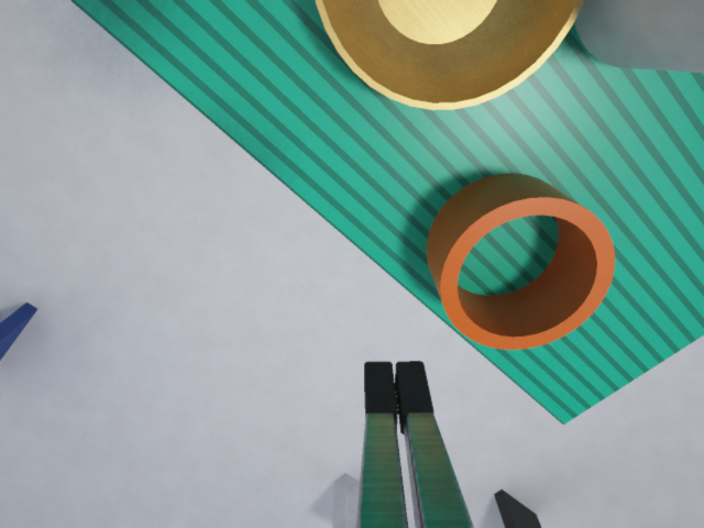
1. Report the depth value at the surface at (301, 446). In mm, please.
1660
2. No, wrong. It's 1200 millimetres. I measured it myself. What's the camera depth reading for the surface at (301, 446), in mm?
1200
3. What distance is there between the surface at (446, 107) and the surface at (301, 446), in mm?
1200
